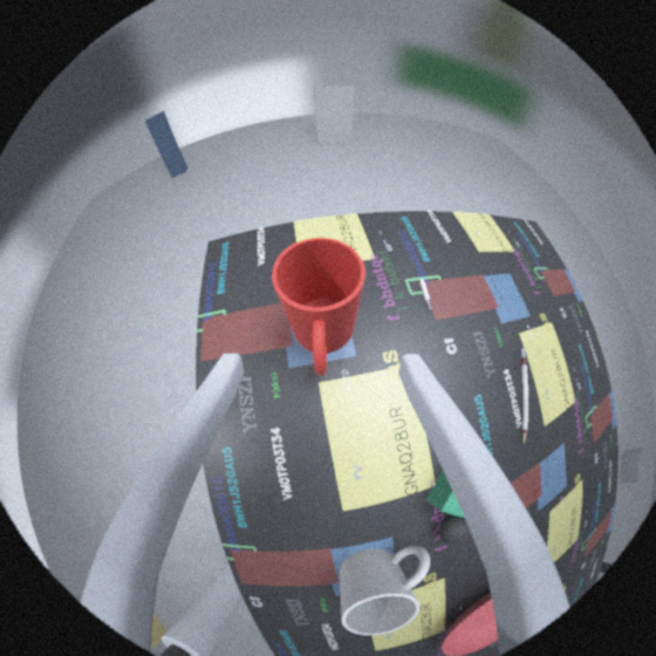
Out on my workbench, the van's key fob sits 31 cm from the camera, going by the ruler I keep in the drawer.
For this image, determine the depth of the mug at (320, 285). 26.5 cm
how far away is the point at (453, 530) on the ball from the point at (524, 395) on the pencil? 20.3 cm
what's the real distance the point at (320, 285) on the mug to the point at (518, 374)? 30.8 cm
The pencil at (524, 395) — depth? 23.1 cm
